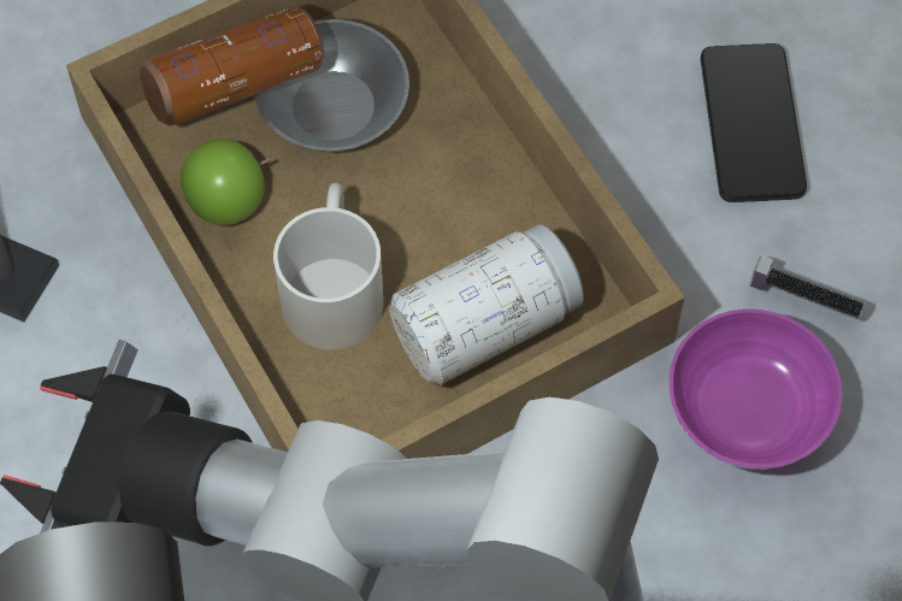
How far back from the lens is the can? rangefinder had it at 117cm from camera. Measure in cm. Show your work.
Distance from the camera = 117.0 cm (from the question)
Answer: 117.0 cm
